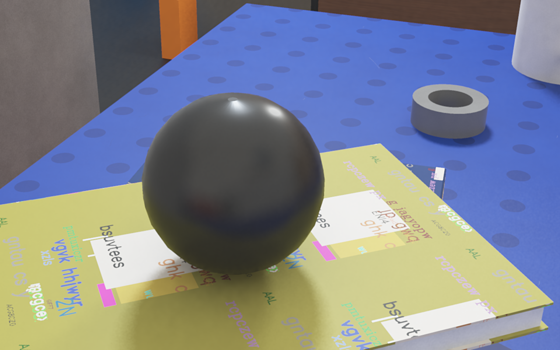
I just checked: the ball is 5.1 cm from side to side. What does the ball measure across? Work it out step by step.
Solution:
True span ≈ 5.1 cm (given)
No estimate is needed, so the answer is 5.1 cm.
